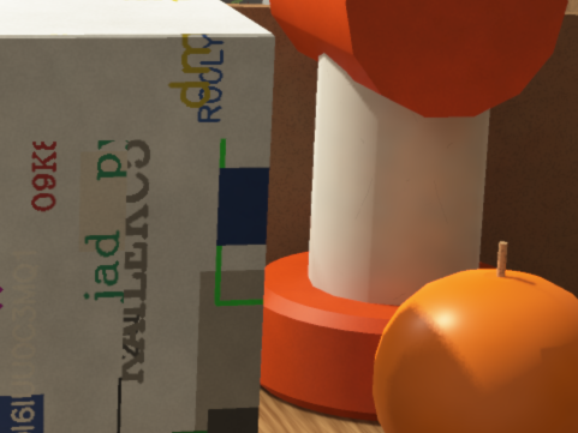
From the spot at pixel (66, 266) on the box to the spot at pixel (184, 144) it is 4.5 cm.
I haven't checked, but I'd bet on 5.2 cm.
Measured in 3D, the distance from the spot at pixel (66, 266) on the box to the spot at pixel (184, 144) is 4.5 cm.
